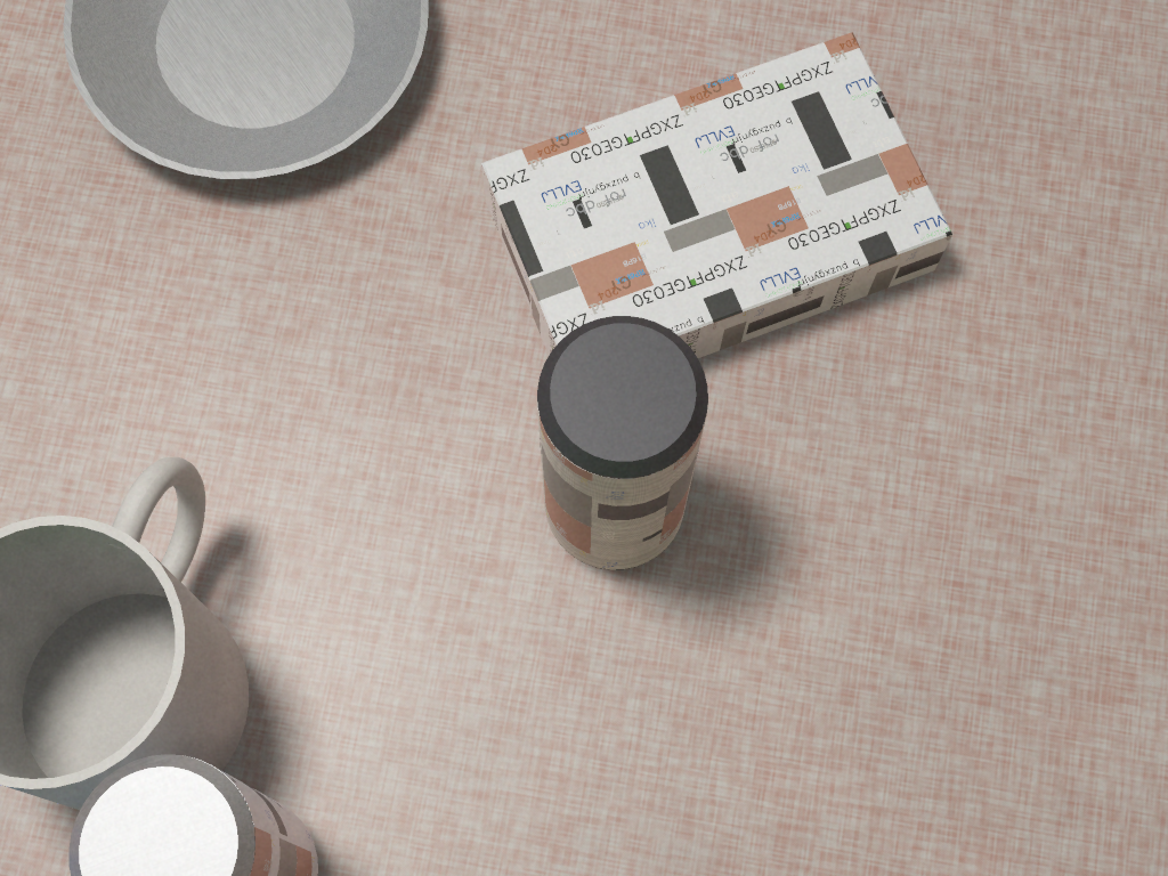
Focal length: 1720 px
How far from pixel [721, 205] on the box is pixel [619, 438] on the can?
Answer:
They're about 162 millimetres apart.
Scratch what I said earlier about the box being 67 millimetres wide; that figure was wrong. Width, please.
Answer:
Somewhere near 98 millimetres.
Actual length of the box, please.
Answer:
It's about 159 millimetres long.
